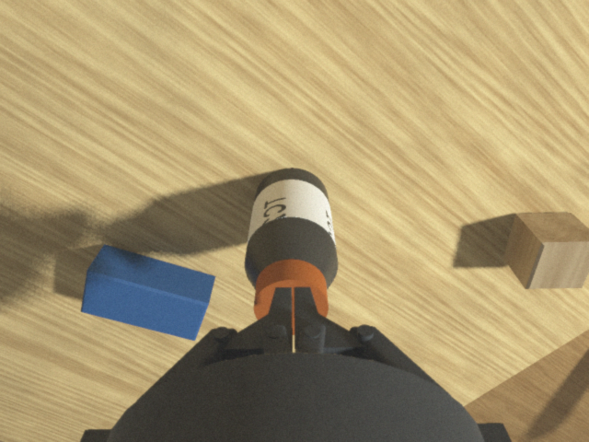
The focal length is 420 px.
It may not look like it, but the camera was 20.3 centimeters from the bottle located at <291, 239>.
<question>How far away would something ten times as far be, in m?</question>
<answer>2.03 m</answer>
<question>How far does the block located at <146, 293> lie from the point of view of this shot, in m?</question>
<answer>approx. 0.28 m</answer>
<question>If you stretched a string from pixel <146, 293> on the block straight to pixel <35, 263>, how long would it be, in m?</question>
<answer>approx. 0.098 m</answer>
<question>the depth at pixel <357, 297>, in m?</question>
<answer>approx. 0.326 m</answer>
